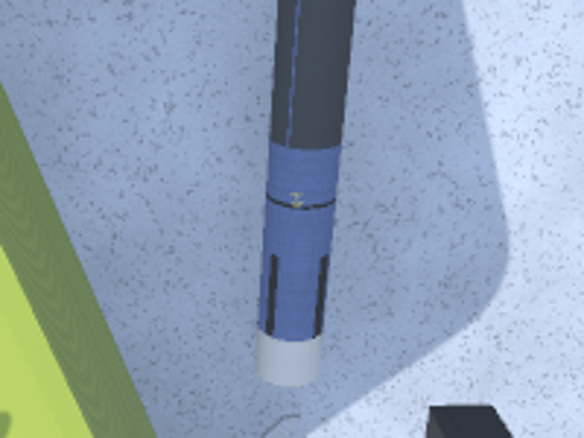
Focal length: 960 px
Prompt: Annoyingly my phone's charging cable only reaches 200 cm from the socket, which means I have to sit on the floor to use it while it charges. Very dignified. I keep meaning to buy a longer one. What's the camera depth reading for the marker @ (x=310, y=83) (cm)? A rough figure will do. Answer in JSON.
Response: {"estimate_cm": 22}

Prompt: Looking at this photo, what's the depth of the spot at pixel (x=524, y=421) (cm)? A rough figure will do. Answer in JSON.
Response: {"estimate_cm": 29}

